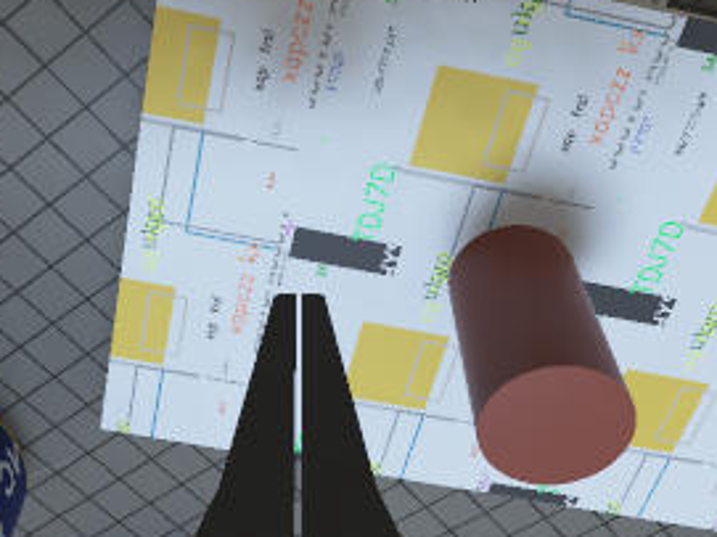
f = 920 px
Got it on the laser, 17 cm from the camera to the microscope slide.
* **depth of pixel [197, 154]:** 18 cm
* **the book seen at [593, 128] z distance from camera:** 18 cm
